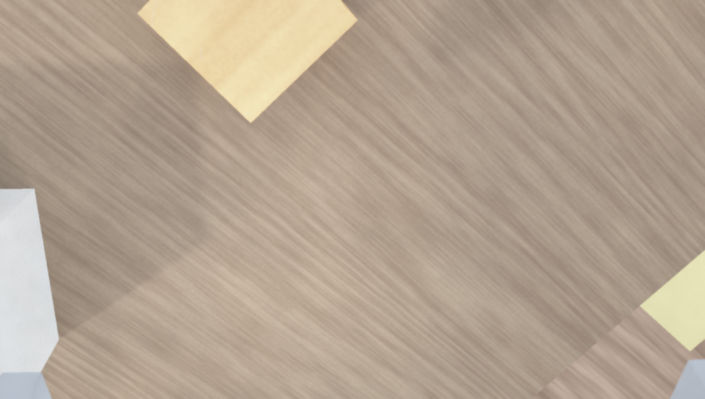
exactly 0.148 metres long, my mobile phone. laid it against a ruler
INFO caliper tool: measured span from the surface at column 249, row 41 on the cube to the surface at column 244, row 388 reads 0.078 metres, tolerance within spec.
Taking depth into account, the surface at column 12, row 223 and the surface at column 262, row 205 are 0.043 metres apart.
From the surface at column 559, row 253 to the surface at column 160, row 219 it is 0.079 metres.
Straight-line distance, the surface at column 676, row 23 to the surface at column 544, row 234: 0.046 metres.
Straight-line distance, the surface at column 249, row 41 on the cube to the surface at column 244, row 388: 0.078 metres.
